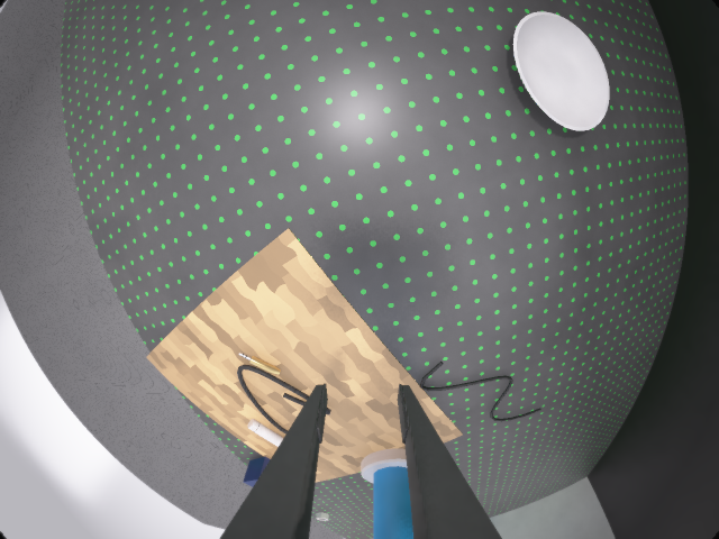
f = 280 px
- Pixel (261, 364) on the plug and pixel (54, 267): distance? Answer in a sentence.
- The direct distance between pixel (261, 364) on the plug and pixel (54, 267) works out to 227.1 centimetres.
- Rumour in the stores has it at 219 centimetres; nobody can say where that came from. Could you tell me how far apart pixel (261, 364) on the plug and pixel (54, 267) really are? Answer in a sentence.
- In the real scene, pixel (261, 364) on the plug and pixel (54, 267) are separated by 227.1 centimetres, point to point.
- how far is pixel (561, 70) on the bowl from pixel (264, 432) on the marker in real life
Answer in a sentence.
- Taking depth into account, pixel (264, 432) on the marker and pixel (561, 70) on the bowl are 49.7 centimetres apart.
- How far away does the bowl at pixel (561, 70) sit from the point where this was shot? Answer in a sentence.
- Relative to the camera, the bowl at pixel (561, 70) sits at a depth of 14.6 centimetres.
